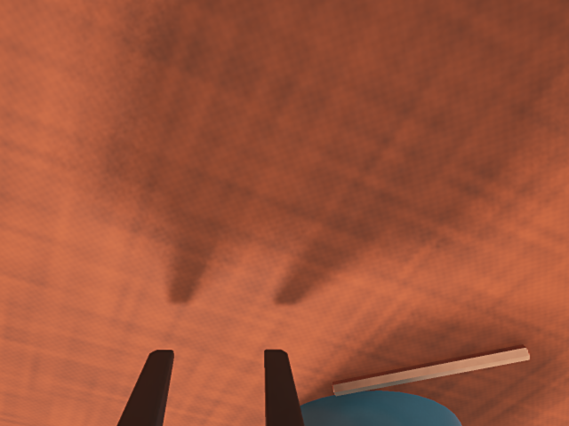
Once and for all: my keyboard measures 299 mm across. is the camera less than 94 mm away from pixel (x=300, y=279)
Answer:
No
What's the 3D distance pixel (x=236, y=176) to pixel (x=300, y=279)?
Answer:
37 mm
